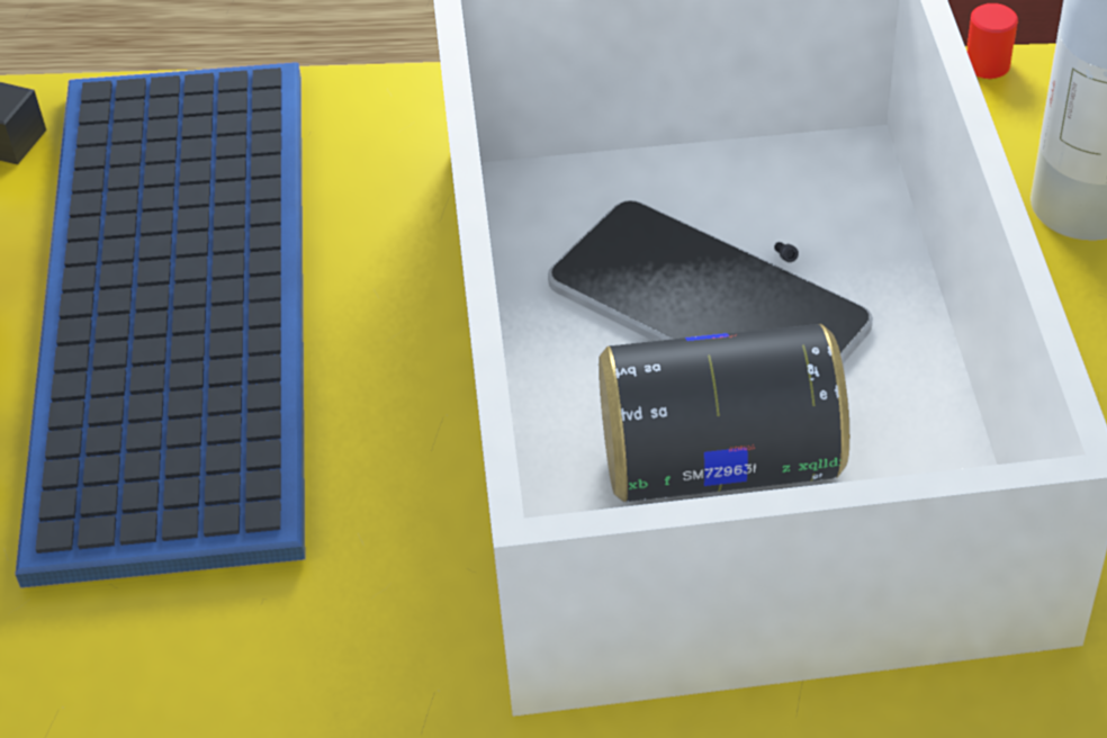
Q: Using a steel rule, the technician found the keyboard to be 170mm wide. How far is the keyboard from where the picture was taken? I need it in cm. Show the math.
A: Actual size = 17.0 cm, as given
Endpoints: (42, 326), (303, 324)
Size in the image = sqrt((303 - 42)^2 + (326 - 324)^2) = 261 px
Focal length ≈ 2060 px
Depth = focal length * actual size / size in the image = 2060 * 17.0 / 261 = 134.2 cm
